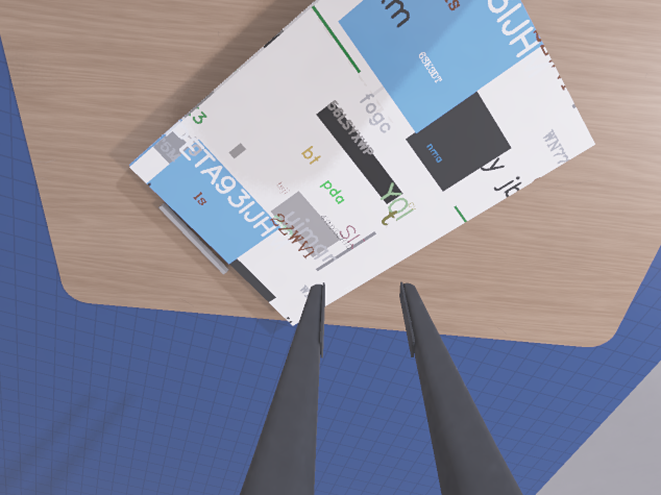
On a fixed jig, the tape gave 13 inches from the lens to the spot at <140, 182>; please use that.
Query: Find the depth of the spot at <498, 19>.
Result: 10.1 inches
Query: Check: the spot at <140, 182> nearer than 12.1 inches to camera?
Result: No
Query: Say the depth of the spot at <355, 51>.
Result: 10.5 inches
